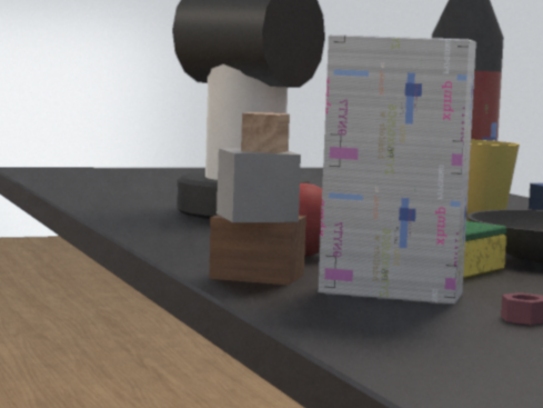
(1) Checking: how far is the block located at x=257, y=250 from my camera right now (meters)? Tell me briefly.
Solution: The block located at x=257, y=250 sits 0.781 metres from the camera.
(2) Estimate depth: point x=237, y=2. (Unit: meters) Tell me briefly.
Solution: The z-distance from the camera to point x=237, y=2 is 1.088 metres.
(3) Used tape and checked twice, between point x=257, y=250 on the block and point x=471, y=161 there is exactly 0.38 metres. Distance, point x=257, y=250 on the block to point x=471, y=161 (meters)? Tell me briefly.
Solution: The vector from point x=257, y=250 on the block to point x=471, y=161 has a length of 0.38 metres.
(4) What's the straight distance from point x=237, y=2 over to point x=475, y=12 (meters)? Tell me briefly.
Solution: A string stretched from point x=237, y=2 to point x=475, y=12 would measure 0.258 metres.
